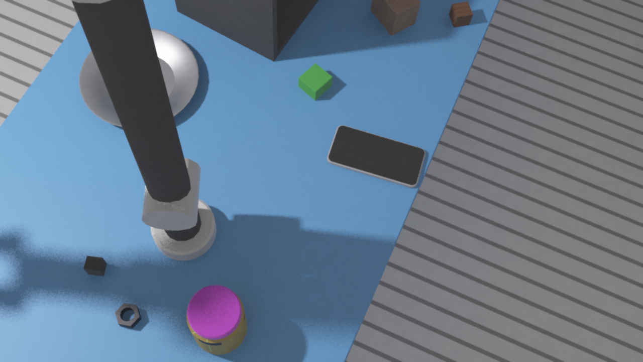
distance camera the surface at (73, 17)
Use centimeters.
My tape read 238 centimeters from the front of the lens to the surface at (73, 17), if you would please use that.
238 centimeters
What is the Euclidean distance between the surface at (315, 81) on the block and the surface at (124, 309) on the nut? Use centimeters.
52 centimeters
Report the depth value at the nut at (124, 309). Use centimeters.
113 centimeters
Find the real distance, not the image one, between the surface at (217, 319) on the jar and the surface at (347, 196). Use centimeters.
34 centimeters
